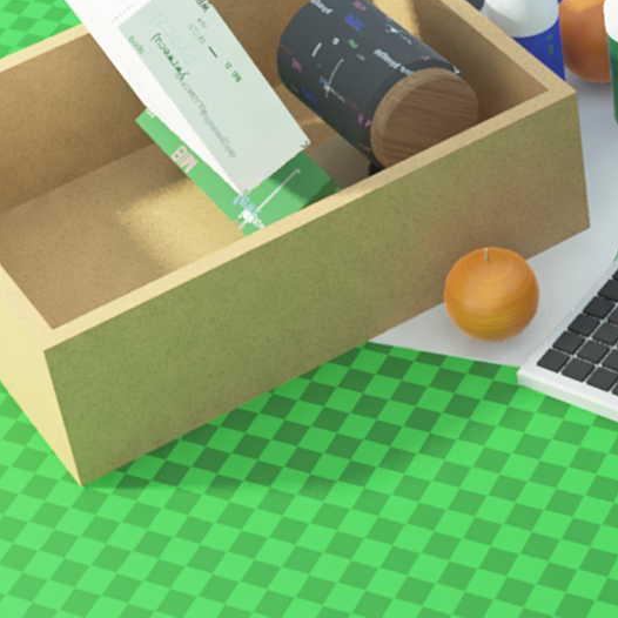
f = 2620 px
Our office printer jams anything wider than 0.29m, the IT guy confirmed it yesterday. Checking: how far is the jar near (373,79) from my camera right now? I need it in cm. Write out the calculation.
True size ≈ 8.5 cm
Edges: (333, 129), (414, 36)
Size in pixels = √((414 − 333)² + (129 − 36)²) = 123 px
Distance from the camera = focal length × true size ÷ size in pixels = 2620 × 8.5 ÷ 123 = 181.1 cm
